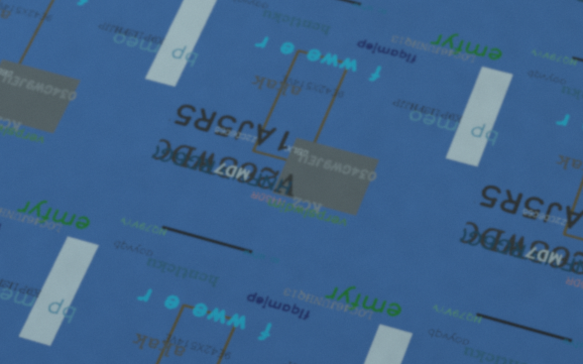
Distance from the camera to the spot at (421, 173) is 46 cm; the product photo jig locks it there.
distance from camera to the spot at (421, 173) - 46 cm
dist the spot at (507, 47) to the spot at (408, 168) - 3.6 cm
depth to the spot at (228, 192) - 46 cm
